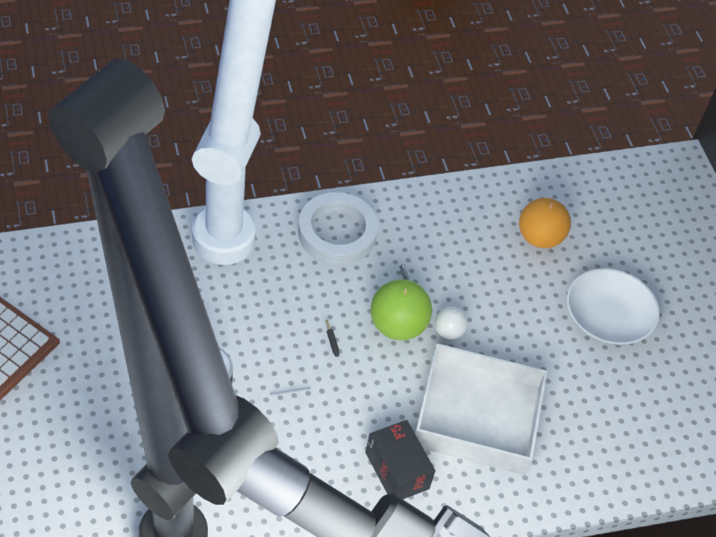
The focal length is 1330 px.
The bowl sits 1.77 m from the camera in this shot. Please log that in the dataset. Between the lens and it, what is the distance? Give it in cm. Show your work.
Distance from the camera = 177.0 cm (as stated)
So the depth is 177.0 cm.
